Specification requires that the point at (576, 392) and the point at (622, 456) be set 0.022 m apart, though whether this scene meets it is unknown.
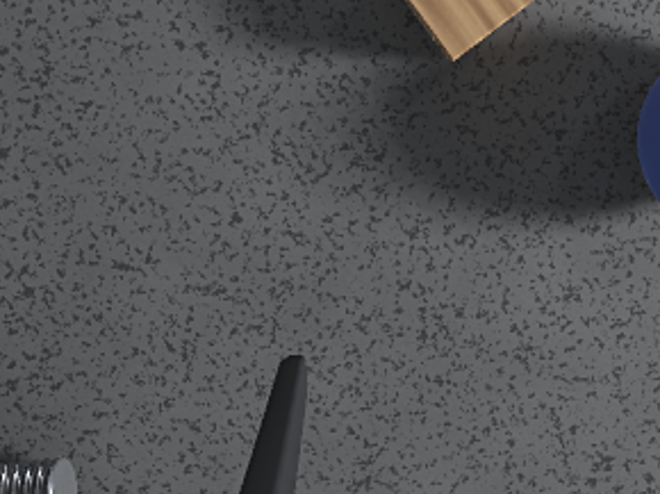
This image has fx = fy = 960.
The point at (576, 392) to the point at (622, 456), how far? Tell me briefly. approx 0.02 m
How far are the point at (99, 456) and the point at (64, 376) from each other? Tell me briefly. My estimate is 0.021 m.
